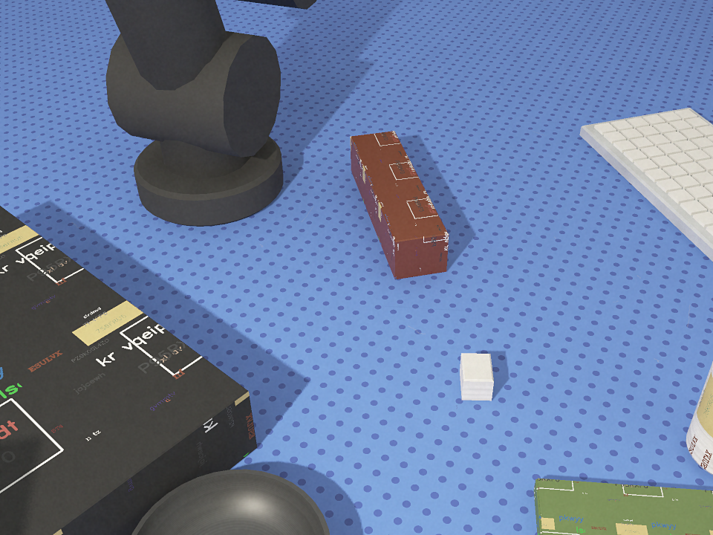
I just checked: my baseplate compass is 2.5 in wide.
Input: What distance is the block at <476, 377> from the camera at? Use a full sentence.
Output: The block at <476, 377> is at a depth of 21.5 in.
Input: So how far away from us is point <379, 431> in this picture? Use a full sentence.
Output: Point <379, 431> is at a depth of 21.2 in.
